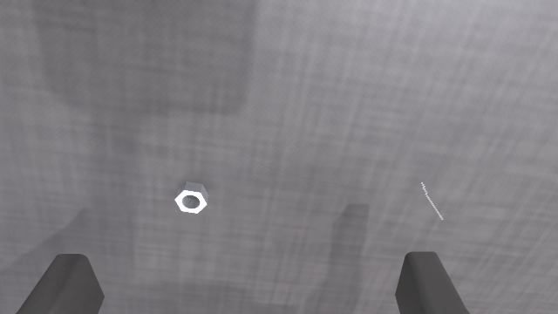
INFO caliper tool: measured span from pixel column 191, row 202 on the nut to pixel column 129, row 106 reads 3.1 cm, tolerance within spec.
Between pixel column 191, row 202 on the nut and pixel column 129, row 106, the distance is 3.1 cm.
